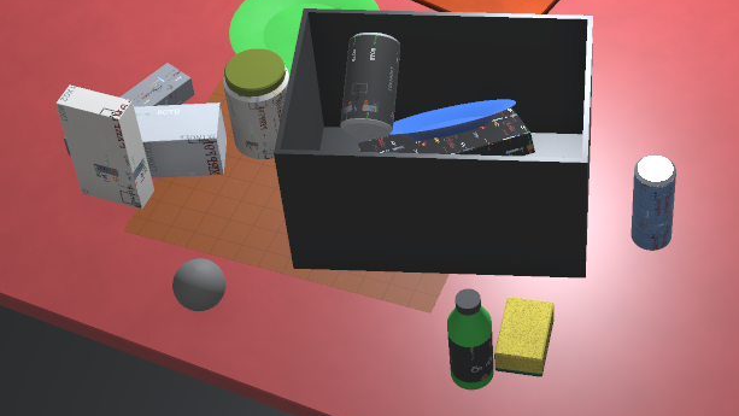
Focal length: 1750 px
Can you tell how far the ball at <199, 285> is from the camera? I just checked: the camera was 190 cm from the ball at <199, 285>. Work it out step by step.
Distance from the camera ≈ 190.0 cm (from the question)
Answer: 190.0 cm
